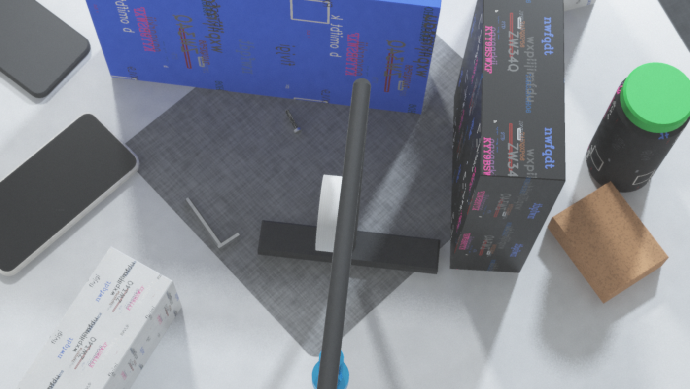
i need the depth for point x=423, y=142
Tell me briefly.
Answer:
Point x=423, y=142 sits 1137 mm from the camera.
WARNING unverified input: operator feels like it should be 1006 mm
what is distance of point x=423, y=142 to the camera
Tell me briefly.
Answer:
Point x=423, y=142 sits 1137 mm from the camera.
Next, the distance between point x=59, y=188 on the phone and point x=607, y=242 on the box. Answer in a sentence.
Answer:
As the crow flies, point x=59, y=188 on the phone to point x=607, y=242 on the box is 490 mm.
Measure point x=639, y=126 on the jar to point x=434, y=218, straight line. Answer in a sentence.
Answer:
Measured in 3D, the distance from point x=639, y=126 on the jar to point x=434, y=218 is 208 mm.
